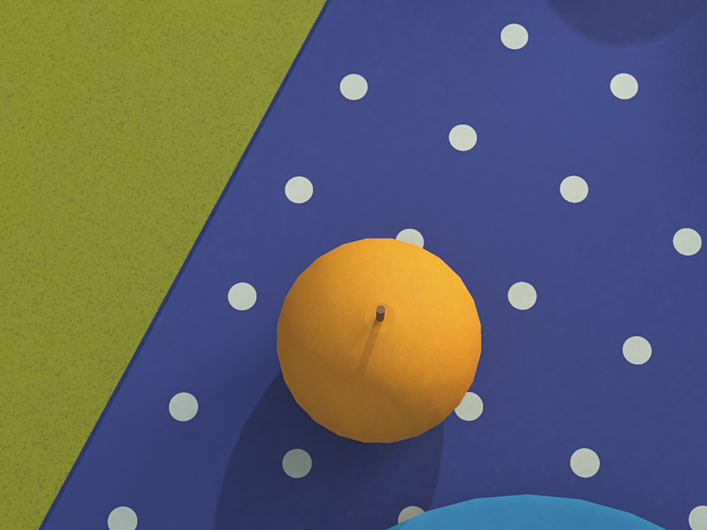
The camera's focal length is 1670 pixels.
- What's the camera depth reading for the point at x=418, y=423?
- roughly 0.506 metres
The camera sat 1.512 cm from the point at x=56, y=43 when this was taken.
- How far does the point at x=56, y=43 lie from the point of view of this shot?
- I think there's been a mix-up: it looks like 1.512 metres, not 1.512 cm.
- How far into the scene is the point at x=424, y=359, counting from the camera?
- roughly 0.495 metres
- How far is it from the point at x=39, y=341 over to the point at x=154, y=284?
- roughly 0.11 metres
